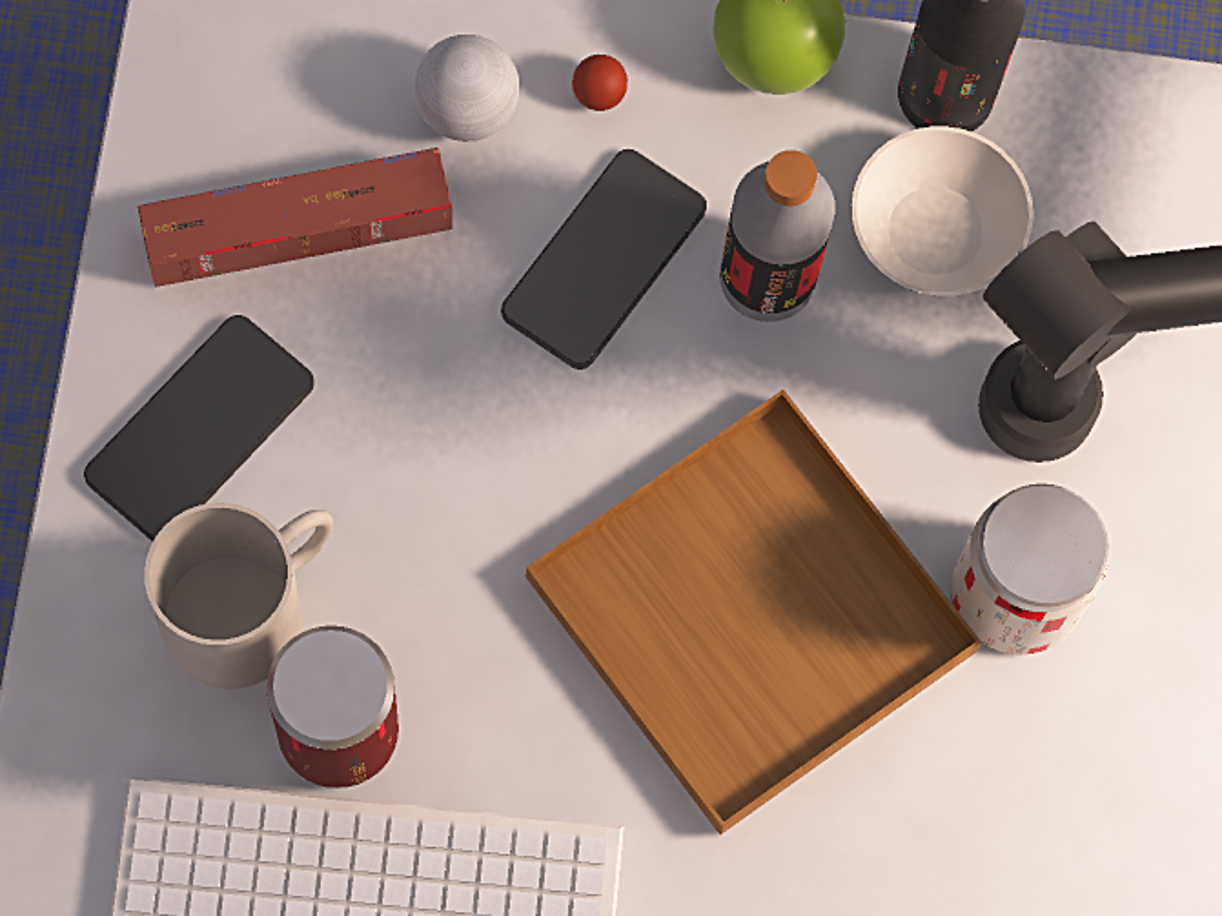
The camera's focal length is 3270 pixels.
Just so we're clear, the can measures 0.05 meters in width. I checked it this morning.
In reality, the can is 0.05 meters wide.
